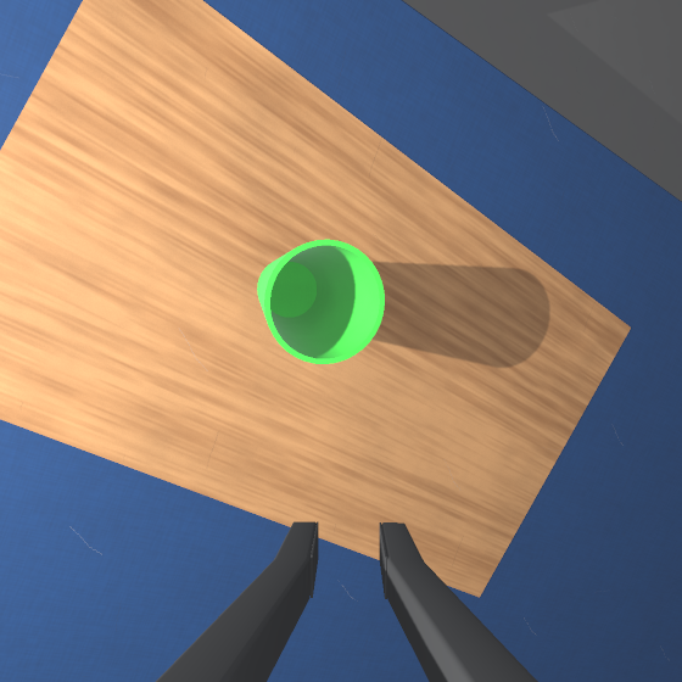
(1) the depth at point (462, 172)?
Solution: Approximately 37.6cm
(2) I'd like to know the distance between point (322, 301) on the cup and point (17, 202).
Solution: Approximately 20cm
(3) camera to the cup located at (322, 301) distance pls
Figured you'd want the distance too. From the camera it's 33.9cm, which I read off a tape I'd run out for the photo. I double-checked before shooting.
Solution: 33.9cm
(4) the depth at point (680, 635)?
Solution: Approximately 56.3cm
